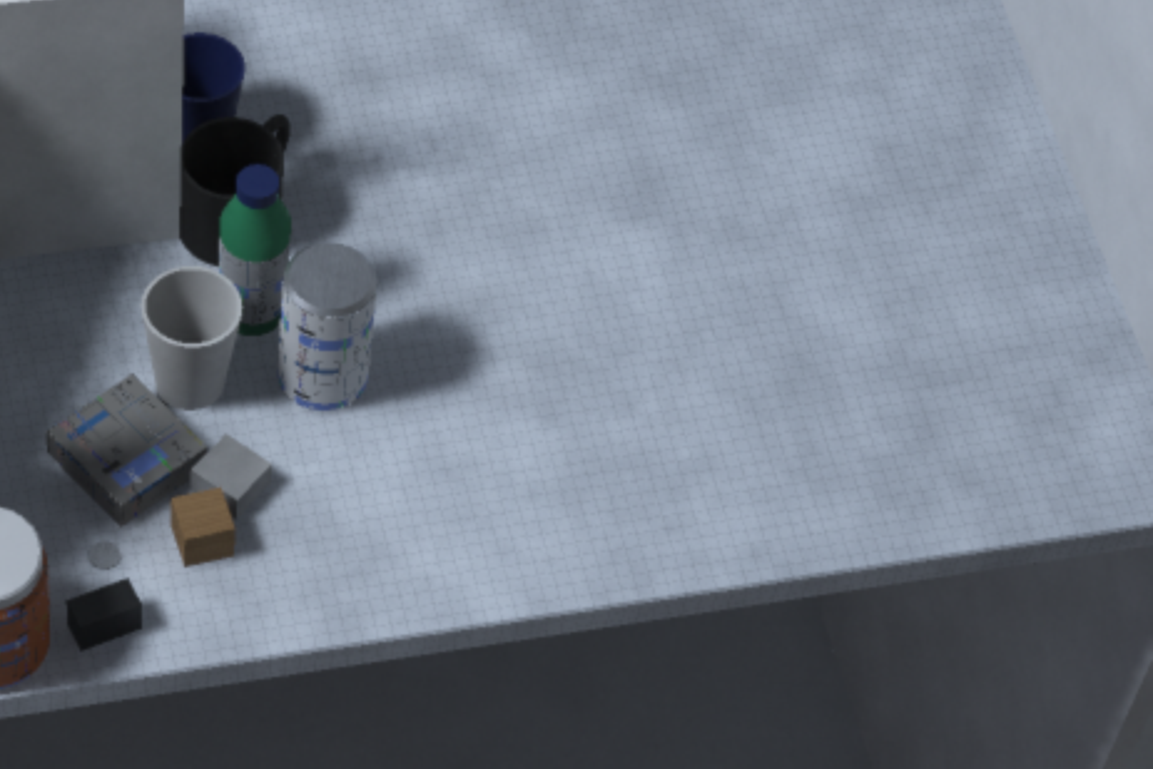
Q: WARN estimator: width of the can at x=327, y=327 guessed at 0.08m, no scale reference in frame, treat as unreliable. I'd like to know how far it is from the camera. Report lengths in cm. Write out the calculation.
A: Physical size: about 6.3 cm
Opposite edges: (283, 323), (372, 329)
Apparent size = sqrt((372 - 283)^2 + (329 - 323)^2) = 89 px
Focal length: about 3650 px
Depth = focal length * physical size / apparent size = 3650 * 6.3 / 89 = 258.4 cm
